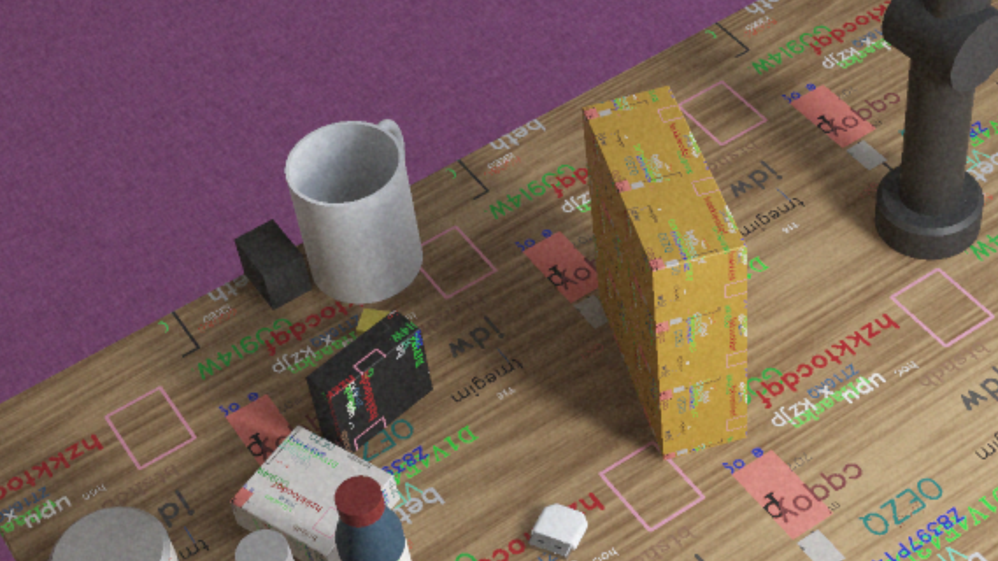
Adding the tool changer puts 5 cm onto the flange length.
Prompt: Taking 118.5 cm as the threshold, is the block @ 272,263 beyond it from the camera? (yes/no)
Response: yes

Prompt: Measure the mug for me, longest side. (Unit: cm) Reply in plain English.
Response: Approximately 13.8 cm.

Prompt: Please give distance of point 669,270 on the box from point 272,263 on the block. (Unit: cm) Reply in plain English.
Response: My estimate is 37.9 cm.

